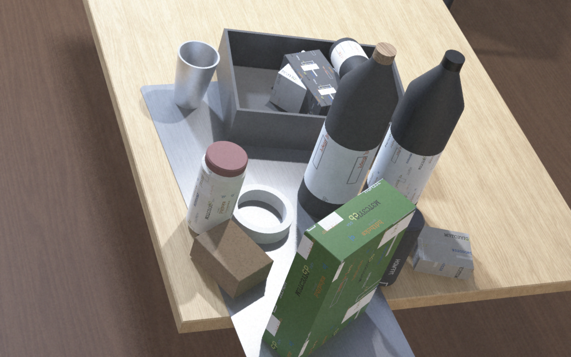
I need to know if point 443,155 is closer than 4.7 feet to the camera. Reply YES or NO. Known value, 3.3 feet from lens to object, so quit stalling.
YES
